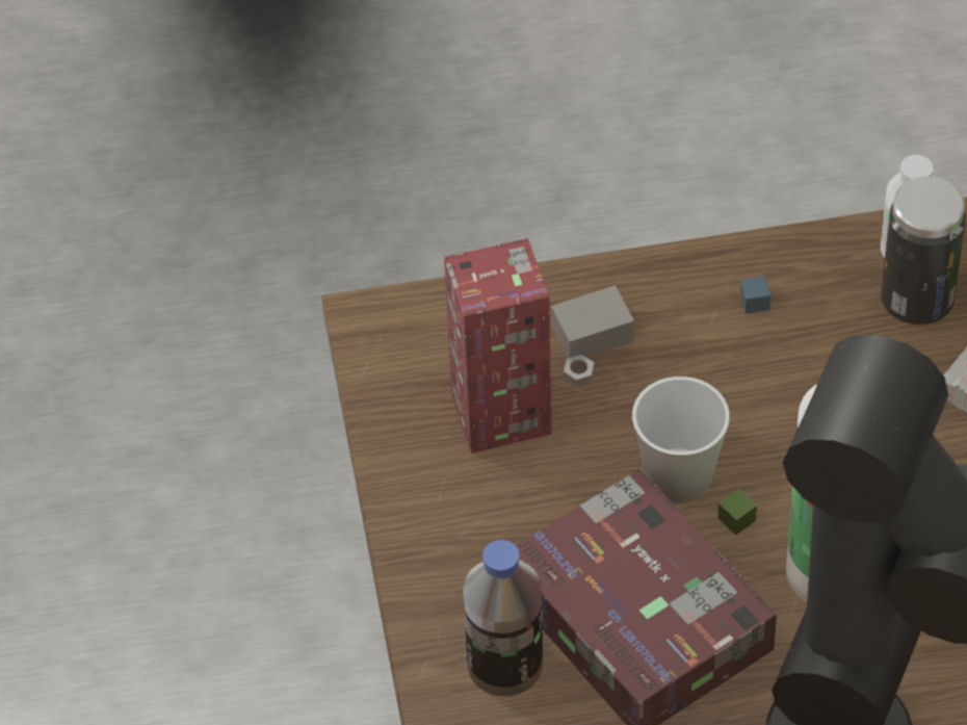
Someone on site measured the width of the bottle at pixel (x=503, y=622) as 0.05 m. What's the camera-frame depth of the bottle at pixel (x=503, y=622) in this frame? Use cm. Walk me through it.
Real size = 5.0 cm (as stated)
Opposite edges: (465, 620), (541, 616)
Apparent size = √((541 - 465)² + (620 - 616)²) = 76 px
Focal length ≈ 3410 px
Distance from the camera = focal length × real size / apparent size = 3410 × 5.0 / 76 = 224.3 cm
